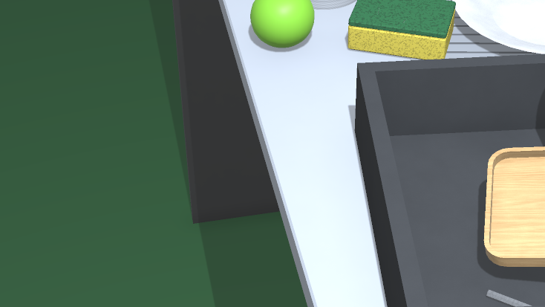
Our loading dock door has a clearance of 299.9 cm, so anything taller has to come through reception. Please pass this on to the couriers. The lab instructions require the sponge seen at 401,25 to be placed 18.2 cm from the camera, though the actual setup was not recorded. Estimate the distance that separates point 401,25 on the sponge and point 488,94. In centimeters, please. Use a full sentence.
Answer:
A string stretched from point 401,25 on the sponge to point 488,94 would measure 14.4 cm.
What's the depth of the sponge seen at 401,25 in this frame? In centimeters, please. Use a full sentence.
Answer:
The sponge seen at 401,25 sits 103.3 cm from the camera.
